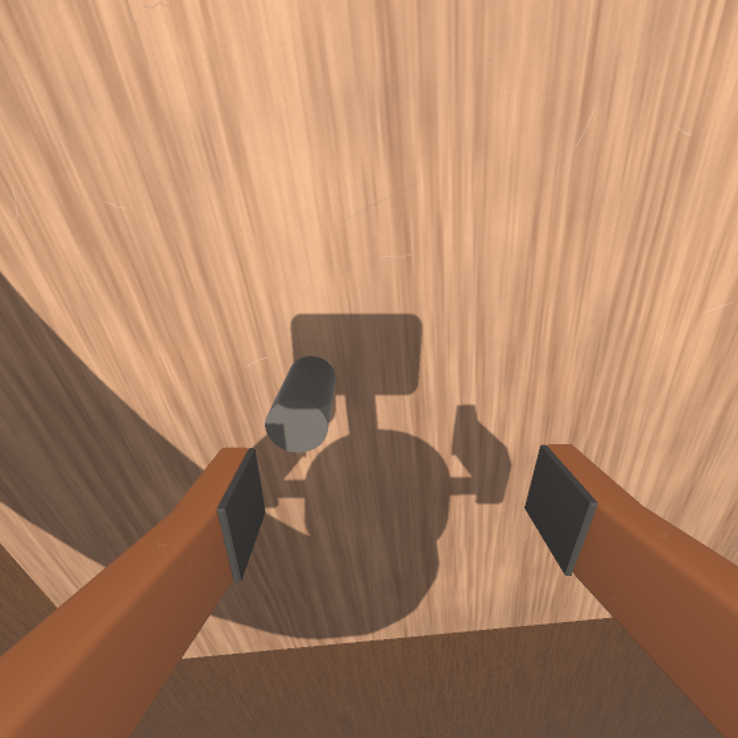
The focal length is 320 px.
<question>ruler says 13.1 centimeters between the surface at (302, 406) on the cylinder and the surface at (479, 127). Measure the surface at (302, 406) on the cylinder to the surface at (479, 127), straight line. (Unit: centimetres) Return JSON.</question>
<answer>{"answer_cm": 13.1}</answer>
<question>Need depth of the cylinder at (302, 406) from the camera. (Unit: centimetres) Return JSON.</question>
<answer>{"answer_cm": 12.3}</answer>
